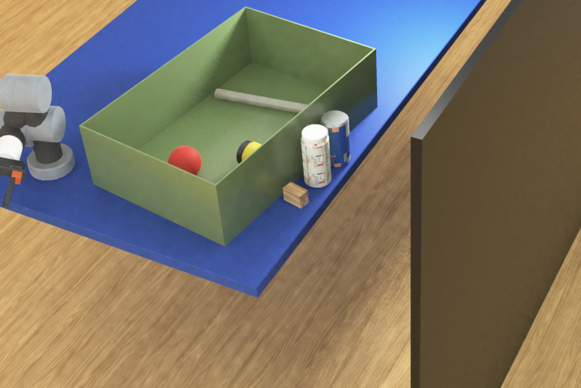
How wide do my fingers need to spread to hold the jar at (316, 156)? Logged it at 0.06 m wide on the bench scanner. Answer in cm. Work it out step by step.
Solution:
True size ~ 6.0 cm (your figure)
So the width is 6.0 cm.
